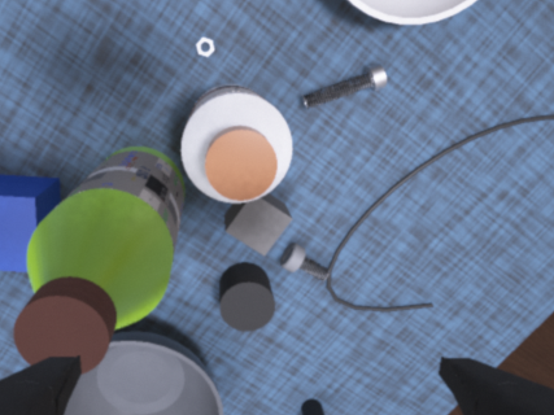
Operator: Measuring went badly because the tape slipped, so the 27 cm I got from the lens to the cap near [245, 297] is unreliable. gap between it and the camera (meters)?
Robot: 0.296 m.
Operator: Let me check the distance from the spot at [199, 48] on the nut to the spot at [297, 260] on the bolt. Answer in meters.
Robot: 0.149 m.
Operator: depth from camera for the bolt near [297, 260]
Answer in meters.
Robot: 0.306 m.
